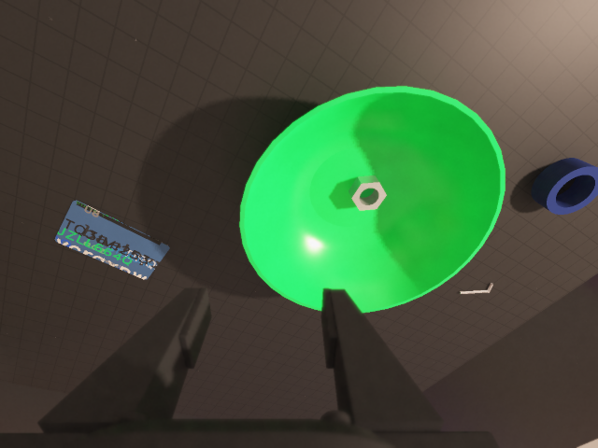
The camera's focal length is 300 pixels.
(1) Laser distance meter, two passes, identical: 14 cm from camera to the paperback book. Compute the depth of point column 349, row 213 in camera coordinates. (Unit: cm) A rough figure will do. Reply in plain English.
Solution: The distance from the camera to point column 349, row 213 is 27 cm.
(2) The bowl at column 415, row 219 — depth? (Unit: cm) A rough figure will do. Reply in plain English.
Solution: The scene depth at the bowl at column 415, row 219 is 27 cm.
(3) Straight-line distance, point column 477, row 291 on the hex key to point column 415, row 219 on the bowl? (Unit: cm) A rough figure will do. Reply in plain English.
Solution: The Euclidean distance from point column 477, row 291 on the hex key to point column 415, row 219 on the bowl measures 16 cm.
